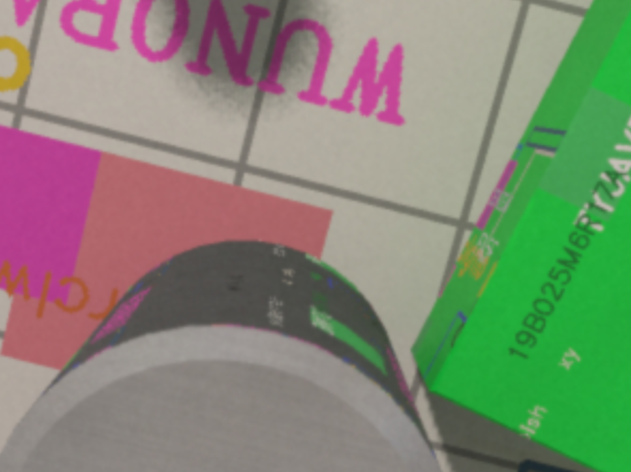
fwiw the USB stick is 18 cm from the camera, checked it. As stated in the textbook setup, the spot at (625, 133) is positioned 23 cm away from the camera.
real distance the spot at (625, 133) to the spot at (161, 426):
11.5 cm
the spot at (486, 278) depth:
23.6 cm
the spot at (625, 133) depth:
23 cm
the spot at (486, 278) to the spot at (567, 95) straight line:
4.3 cm
